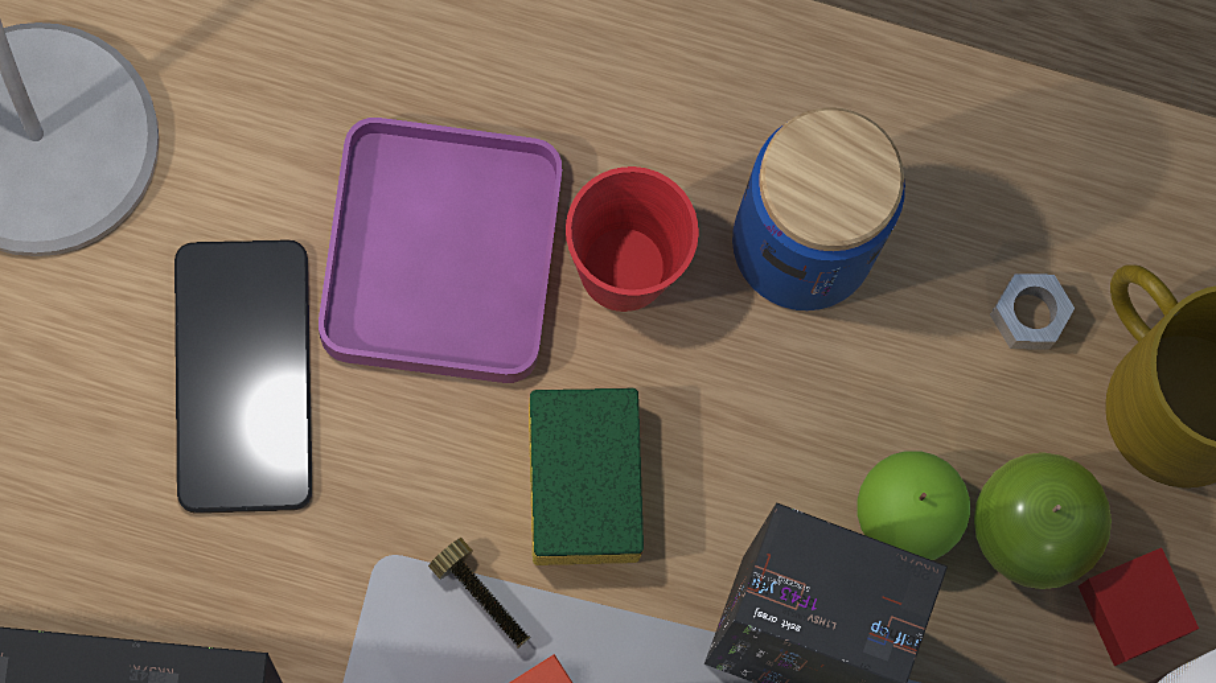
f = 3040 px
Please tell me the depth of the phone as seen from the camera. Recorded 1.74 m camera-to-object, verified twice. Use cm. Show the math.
Distance = 174.0 cm (as stated)
There's nothing to calculate: the depth is 174.0 cm.
